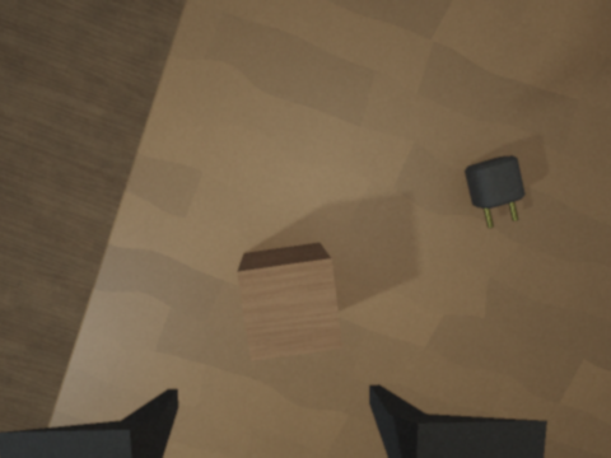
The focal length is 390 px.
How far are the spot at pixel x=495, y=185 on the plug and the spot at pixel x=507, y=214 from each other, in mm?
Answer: ~44 mm.
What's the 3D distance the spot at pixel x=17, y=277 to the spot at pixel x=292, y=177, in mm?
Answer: ~911 mm.
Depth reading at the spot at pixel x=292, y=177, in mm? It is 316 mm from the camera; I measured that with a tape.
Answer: 316 mm.
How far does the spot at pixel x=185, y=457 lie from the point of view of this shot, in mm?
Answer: ~341 mm.
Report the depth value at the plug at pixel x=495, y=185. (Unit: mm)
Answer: ~303 mm.
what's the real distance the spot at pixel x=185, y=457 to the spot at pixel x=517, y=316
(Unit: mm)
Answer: ~316 mm.
